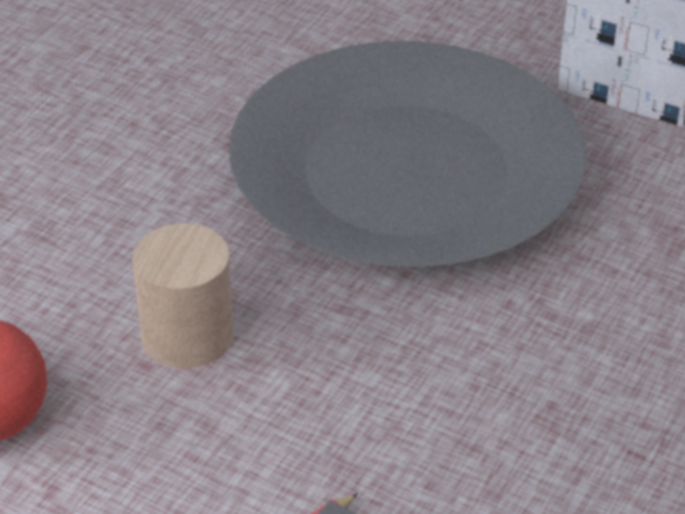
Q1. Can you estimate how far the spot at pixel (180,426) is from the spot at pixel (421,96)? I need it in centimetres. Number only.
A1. 32

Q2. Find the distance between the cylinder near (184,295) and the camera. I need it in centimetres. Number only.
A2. 96

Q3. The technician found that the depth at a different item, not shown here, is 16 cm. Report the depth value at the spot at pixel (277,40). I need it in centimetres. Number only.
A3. 123

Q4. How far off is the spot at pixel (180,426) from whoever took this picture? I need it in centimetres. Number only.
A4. 96

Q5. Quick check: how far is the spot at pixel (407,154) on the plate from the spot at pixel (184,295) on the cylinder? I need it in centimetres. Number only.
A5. 24

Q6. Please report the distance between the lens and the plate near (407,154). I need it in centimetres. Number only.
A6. 113

